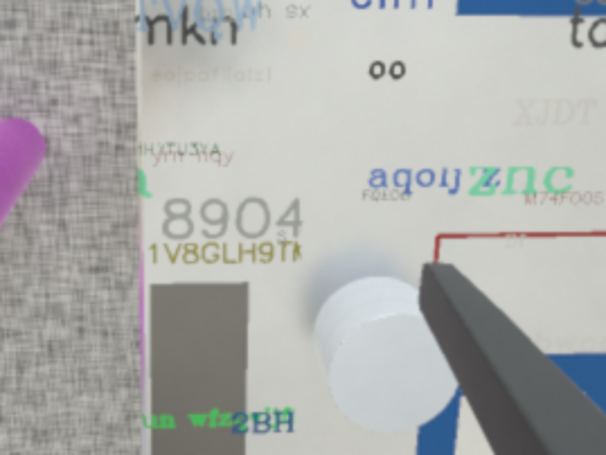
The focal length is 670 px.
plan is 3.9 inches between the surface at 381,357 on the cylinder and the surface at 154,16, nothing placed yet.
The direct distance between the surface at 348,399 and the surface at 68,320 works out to 33.7 inches.
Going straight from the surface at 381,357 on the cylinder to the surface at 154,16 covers 6.3 inches.
